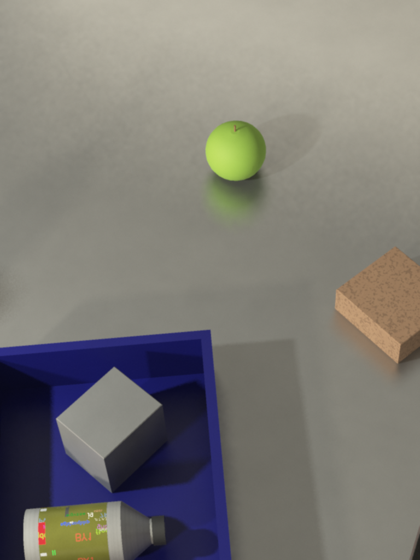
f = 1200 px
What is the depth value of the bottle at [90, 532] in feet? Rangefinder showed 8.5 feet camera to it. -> It's 8.5 feet.
